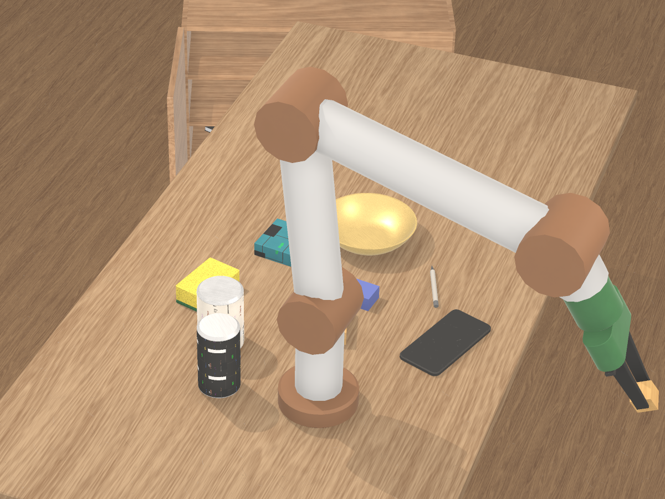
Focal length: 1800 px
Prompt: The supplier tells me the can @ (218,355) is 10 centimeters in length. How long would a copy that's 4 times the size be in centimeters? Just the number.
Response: 40

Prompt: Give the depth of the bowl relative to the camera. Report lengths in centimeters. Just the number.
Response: 237

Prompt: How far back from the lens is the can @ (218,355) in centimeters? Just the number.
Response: 205

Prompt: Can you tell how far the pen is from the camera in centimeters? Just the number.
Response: 226

